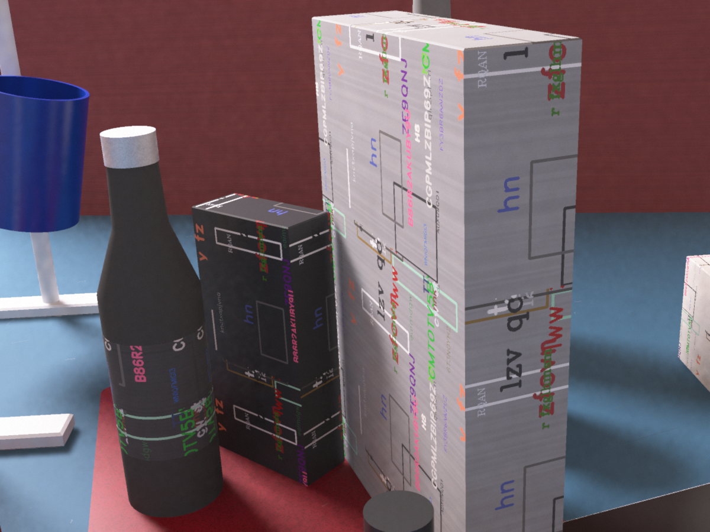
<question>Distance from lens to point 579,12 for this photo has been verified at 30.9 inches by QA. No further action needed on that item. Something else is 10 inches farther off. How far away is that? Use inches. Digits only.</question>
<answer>40.9</answer>
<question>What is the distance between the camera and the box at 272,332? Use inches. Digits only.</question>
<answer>16.6</answer>
